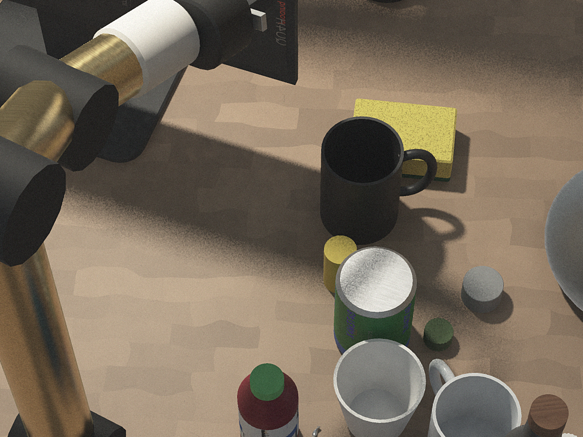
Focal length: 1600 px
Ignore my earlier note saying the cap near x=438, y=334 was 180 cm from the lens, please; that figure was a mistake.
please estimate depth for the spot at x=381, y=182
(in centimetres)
150.3 cm
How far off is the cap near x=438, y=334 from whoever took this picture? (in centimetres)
152.6 cm
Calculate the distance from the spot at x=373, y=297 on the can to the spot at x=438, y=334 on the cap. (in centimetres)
11.4 cm
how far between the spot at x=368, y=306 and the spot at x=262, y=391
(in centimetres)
12.9 cm
